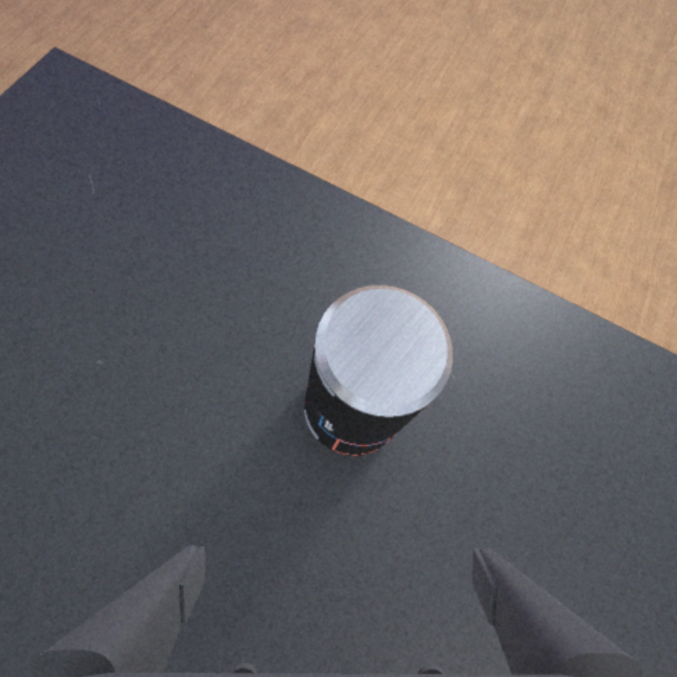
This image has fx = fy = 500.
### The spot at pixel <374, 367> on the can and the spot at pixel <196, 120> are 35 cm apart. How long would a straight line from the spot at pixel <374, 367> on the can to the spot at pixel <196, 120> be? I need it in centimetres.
The answer is 35 cm.

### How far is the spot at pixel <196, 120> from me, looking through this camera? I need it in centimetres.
The camera is 48.3 cm from the spot at pixel <196, 120>.

